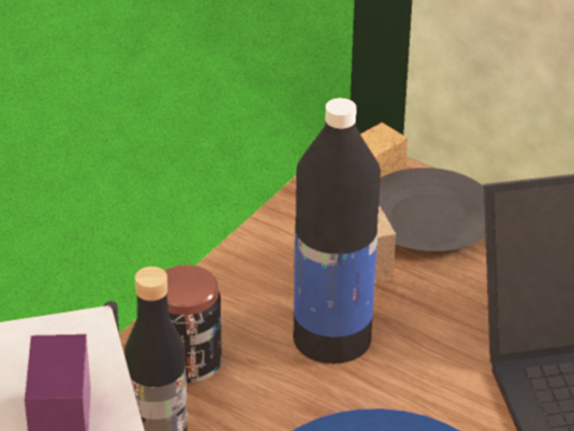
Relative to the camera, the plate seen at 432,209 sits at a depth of 2.14 m.
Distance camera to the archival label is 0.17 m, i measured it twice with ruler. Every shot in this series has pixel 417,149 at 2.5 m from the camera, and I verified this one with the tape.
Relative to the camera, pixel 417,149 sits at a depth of 2.5 m.
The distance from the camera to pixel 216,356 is 1.91 m.
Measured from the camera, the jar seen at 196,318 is 1.86 m away.
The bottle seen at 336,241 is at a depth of 1.84 m.
